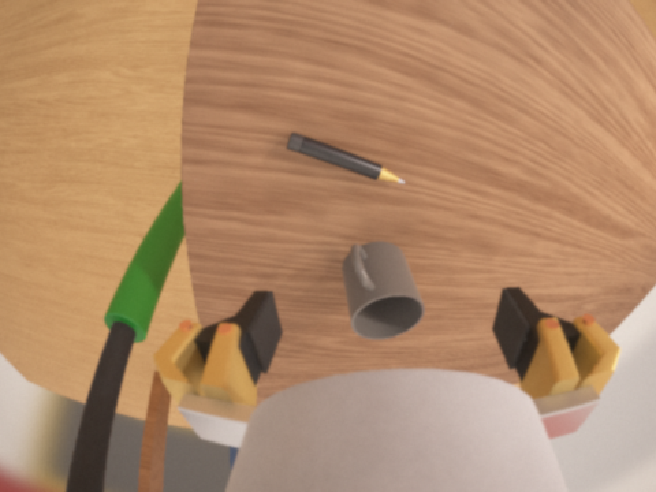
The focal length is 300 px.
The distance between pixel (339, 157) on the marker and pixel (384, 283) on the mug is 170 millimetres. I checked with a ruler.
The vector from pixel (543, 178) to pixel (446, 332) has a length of 421 millimetres.
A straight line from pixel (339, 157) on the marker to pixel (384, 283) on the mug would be 170 millimetres long.
